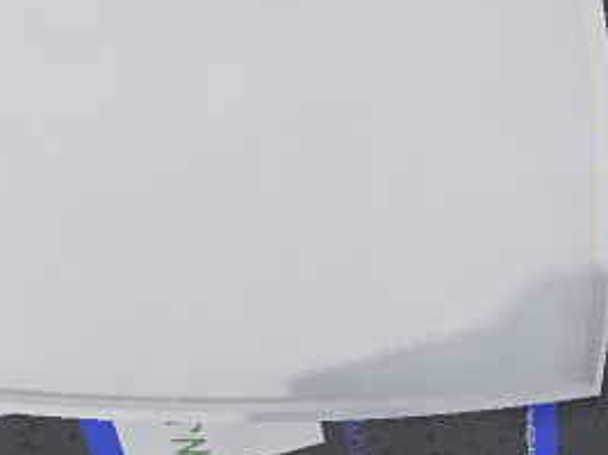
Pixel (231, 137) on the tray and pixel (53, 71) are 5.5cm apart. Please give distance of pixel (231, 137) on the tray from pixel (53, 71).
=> 5.5cm
